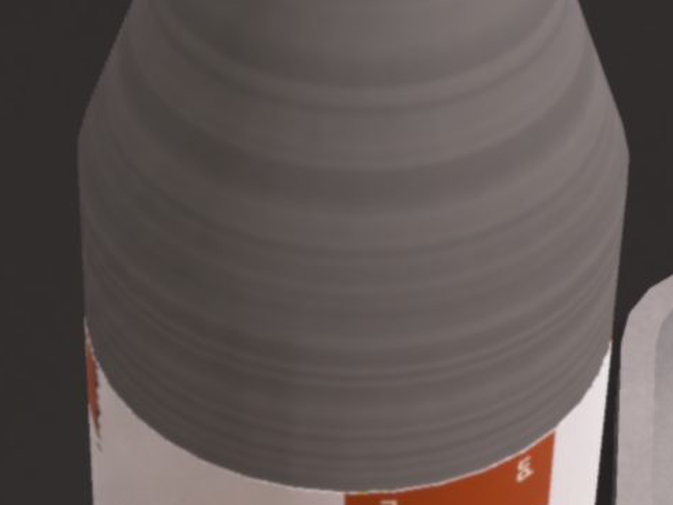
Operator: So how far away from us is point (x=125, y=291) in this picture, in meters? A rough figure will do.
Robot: ~0.33 meters
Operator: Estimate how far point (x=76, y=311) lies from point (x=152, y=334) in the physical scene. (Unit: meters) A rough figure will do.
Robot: ~0.19 meters
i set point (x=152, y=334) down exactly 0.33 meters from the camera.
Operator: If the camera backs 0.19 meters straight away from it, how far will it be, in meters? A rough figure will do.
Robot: 0.52 meters
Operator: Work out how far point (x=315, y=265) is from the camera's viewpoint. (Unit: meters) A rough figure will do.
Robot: ~0.32 meters
